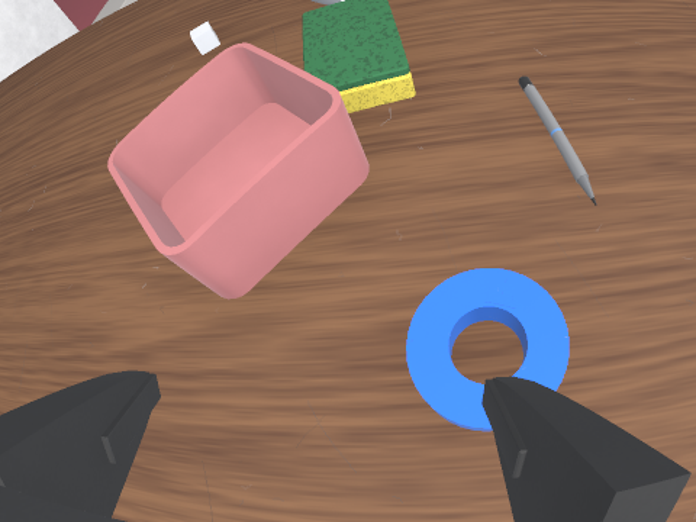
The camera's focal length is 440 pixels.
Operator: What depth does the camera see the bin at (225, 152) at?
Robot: 0.281 m or so.
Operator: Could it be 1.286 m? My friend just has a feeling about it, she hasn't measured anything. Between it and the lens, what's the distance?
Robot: Somewhere near 0.281 m.
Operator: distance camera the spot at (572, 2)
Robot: Close to 0.264 m.
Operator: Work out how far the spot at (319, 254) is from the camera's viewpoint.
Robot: Close to 0.23 m.
